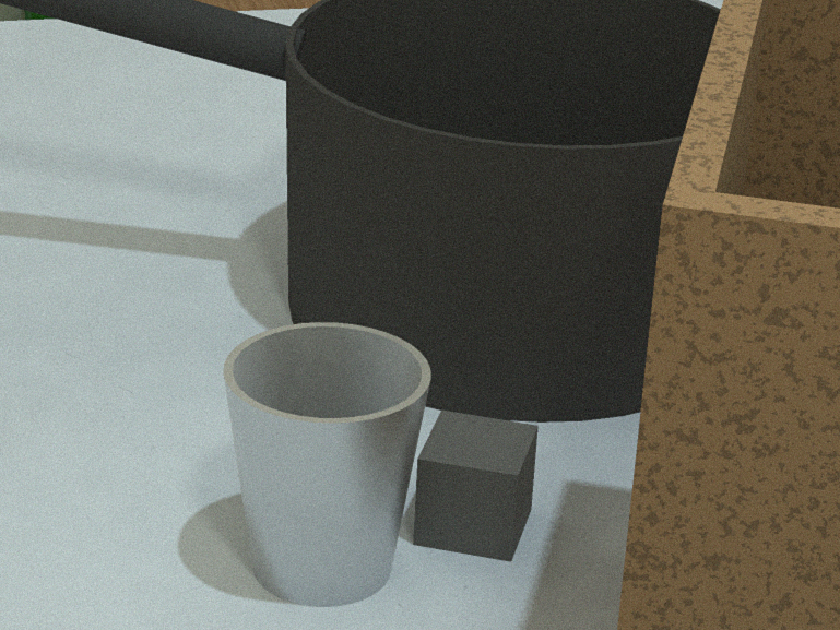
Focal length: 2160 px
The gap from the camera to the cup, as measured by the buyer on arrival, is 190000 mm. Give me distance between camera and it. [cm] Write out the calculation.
190000 mm can't be right, so I'll go by the picture.
Actual size ≈ 9.4 cm
Edge pixels: (319, 322), (361, 600)
Apparent size = √((361 - 319)² + (600 - 322)²) = 281 px
Depth = focal length · actual size / apparent size = 2160 · 9.4 / 281 = 72.3 cm
